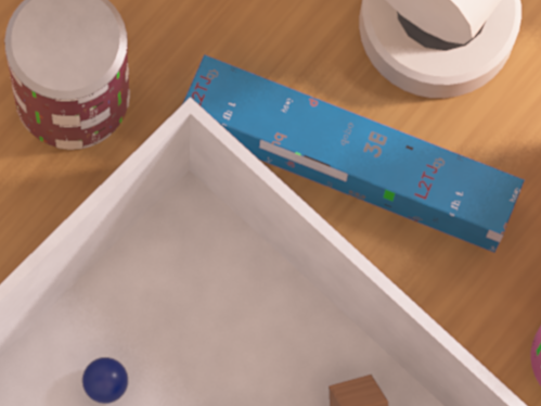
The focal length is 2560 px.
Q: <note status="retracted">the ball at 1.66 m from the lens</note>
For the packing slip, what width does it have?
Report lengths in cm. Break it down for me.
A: Depth ≈ 157.4 cm
Opposite edges: (89, 396), (121, 364)
Span in the image = sqrt((121 - 89)^2 + (396 - 364)^2) = 45 px
True span = depth * span in the image / focal length = 157.4 * 45 / 2560 = 2.8 cm
